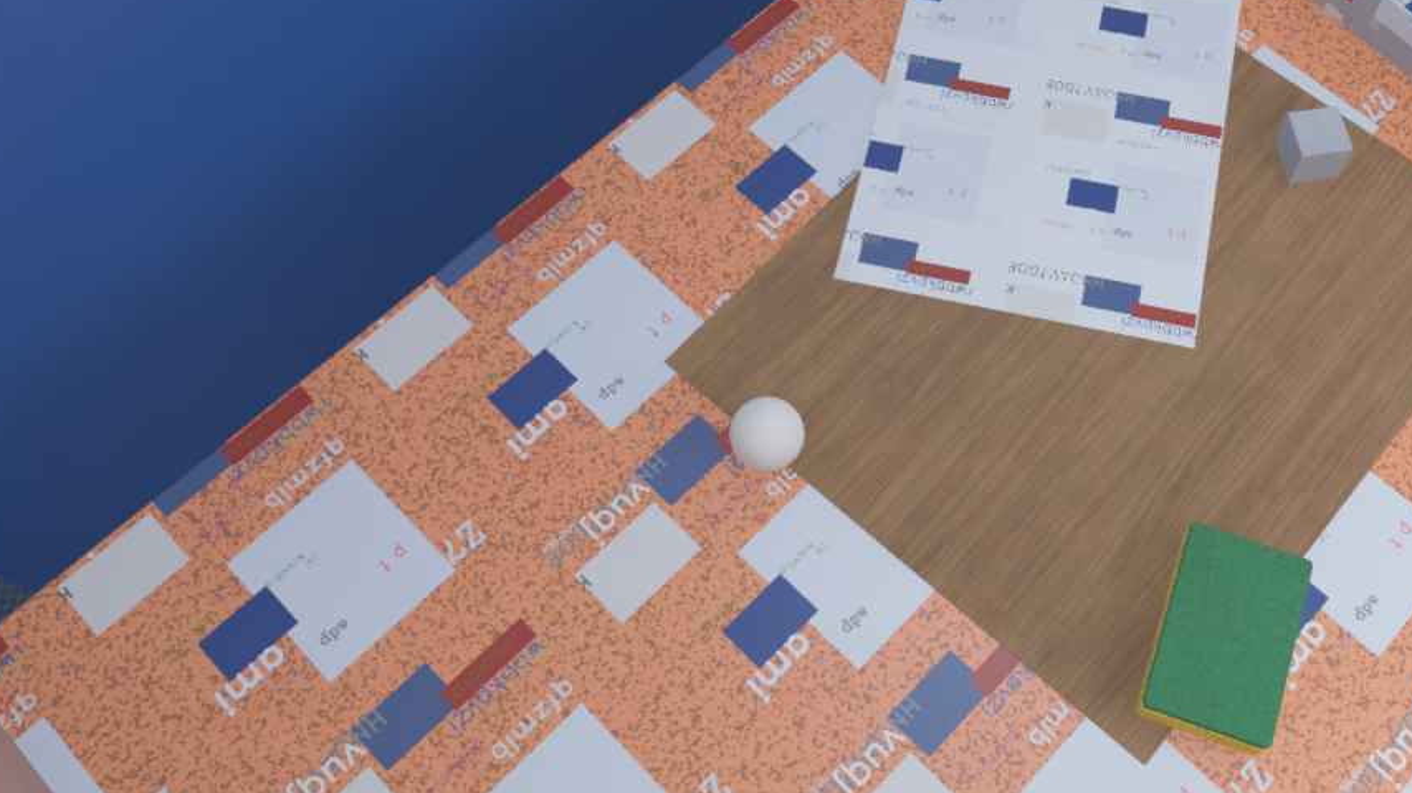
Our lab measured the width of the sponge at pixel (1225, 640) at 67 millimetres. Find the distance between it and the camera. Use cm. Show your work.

Physical size = 6.7 cm (given)
Edge pixels: (1159, 620), (1291, 657)
Size in the image = sqrt((1291 - 1159)**2 + (657 - 620)**2) = 137 px
Focal length ~ 1410 px
Distance = focal length * physical size / size in the image = 1410 * 6.7 / 137 = 69.0 cm
